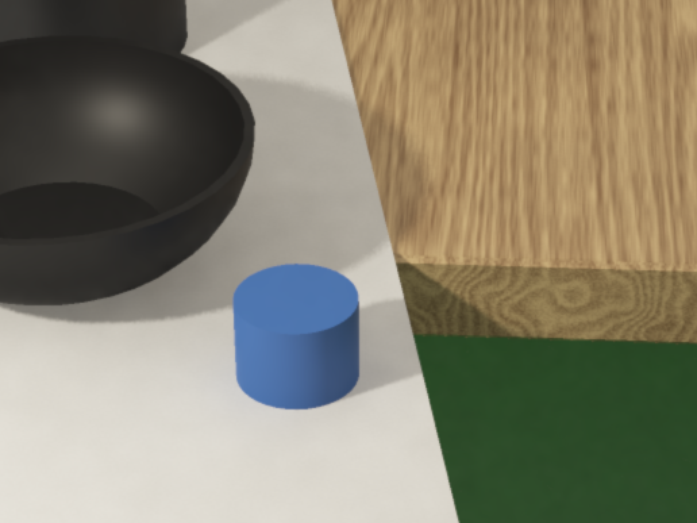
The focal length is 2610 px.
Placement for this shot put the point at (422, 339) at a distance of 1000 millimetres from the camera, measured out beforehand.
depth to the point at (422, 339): 1000 millimetres
